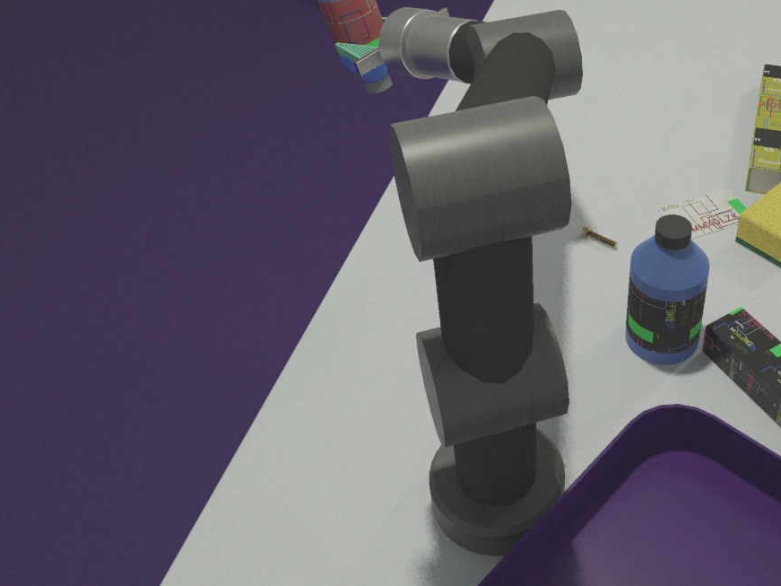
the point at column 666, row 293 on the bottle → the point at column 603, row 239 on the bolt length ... 18.1 cm
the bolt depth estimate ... 96.8 cm
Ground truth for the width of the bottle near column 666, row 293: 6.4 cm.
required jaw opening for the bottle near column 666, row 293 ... 6.4 cm
